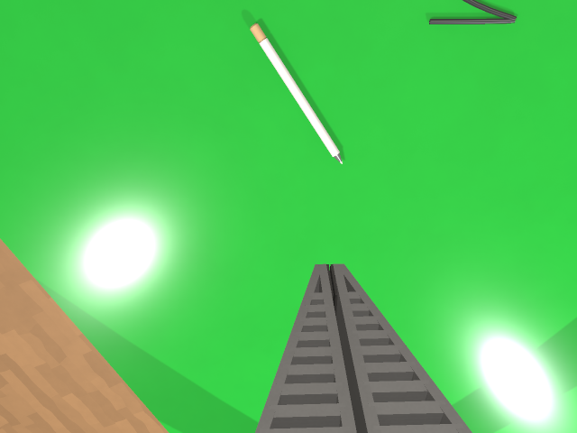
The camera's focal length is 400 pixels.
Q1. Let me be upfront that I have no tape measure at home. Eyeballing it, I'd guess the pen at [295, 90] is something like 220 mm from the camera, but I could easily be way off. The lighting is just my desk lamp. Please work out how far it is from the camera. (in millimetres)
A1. Approx. 301 mm.

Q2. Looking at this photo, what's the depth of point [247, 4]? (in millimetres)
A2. Approx. 286 mm.

